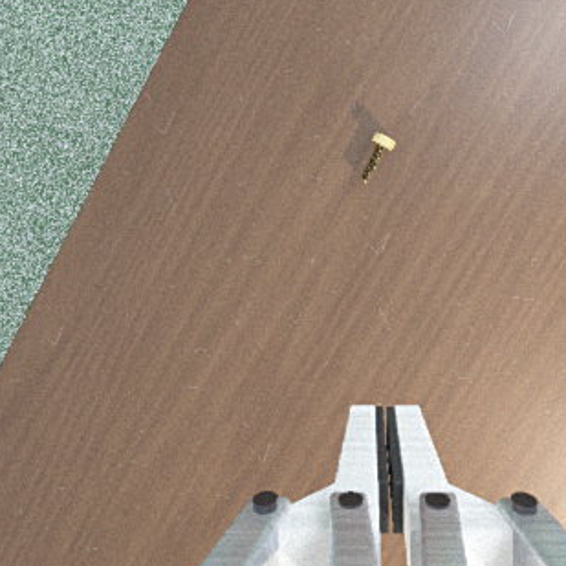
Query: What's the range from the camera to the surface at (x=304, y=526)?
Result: 9.1 centimetres.
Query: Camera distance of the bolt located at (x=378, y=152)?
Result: 40 centimetres.
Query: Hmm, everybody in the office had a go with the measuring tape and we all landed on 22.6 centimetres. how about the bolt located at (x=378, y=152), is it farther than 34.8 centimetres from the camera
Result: No.
